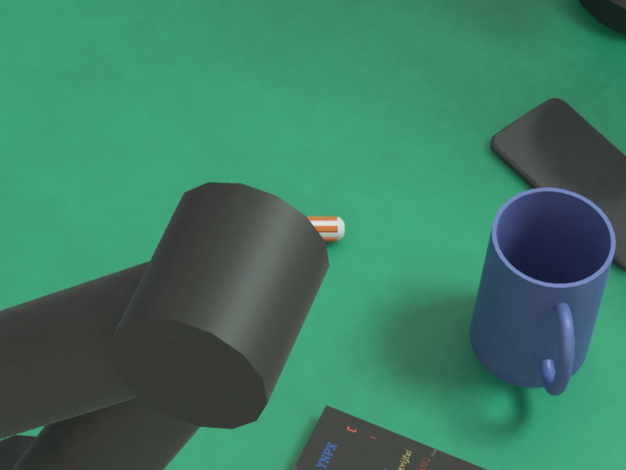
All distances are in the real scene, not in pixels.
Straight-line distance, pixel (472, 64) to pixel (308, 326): 26 centimetres.
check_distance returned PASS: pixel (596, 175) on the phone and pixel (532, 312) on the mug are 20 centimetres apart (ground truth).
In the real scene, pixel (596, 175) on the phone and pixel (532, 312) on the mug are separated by 20 centimetres, point to point.
